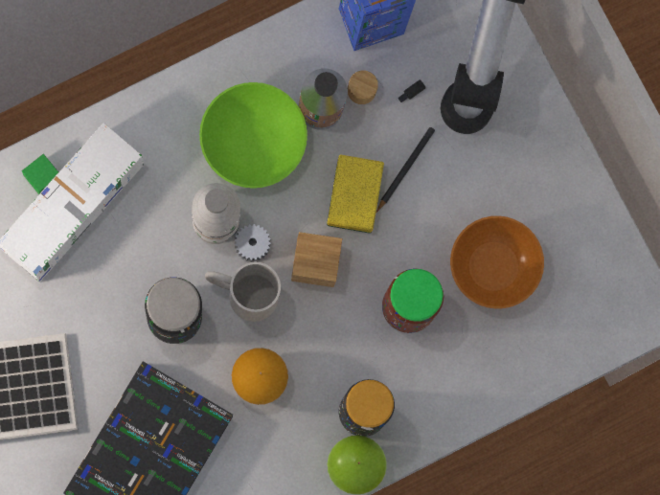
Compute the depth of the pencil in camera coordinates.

317 cm from the camera.

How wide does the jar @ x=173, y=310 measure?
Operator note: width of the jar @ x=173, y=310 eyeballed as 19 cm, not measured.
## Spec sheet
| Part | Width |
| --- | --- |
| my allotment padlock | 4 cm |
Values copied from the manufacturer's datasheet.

Approximately 7 cm.

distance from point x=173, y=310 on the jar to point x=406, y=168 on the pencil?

40 cm

